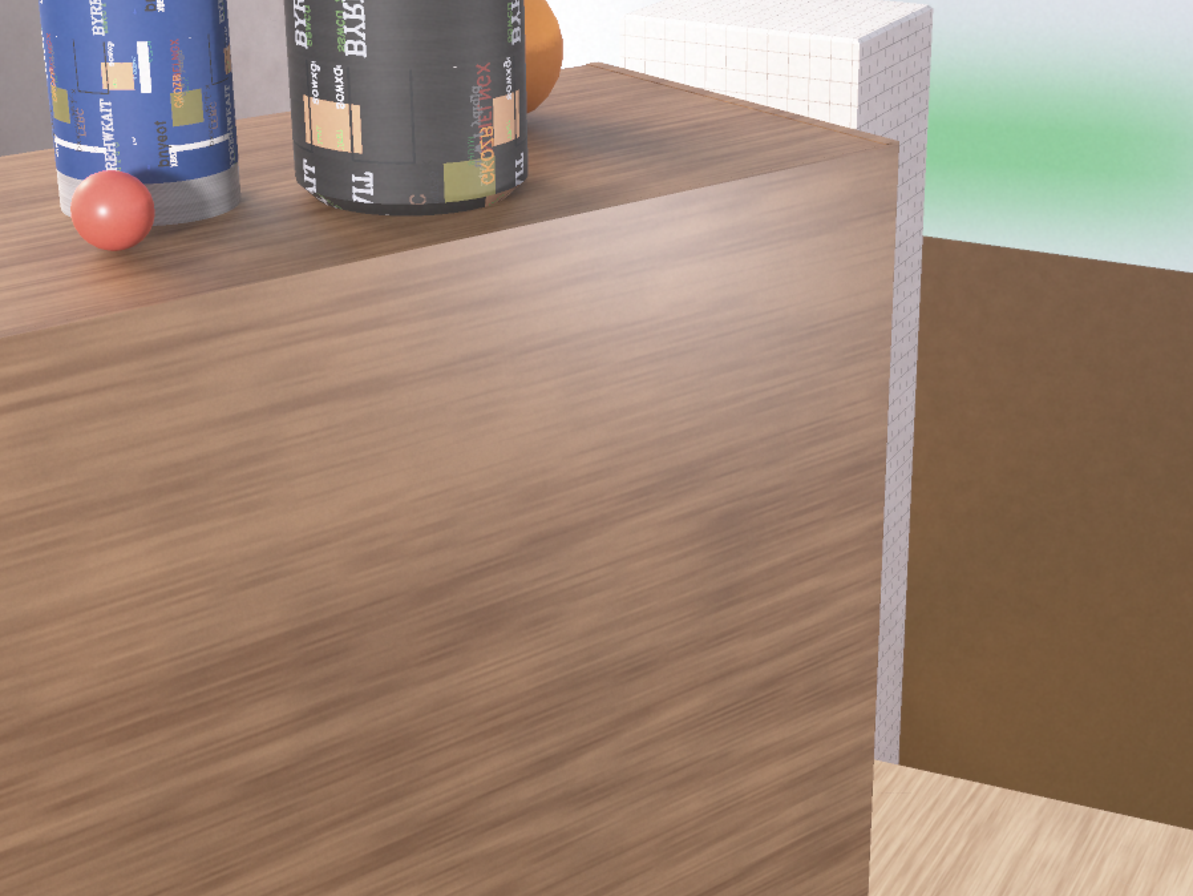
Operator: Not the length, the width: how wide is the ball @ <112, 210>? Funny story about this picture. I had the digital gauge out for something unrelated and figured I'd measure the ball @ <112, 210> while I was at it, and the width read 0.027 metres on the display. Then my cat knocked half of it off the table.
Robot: The width across the ball @ <112, 210> works out to 0.027 metres.
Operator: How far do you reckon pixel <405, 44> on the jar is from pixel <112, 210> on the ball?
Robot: The distance from pixel <405, 44> on the jar to pixel <112, 210> on the ball is 0.118 metres.
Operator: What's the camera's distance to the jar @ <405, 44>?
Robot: Relative to the camera, the jar @ <405, 44> sits at a depth of 0.773 metres.
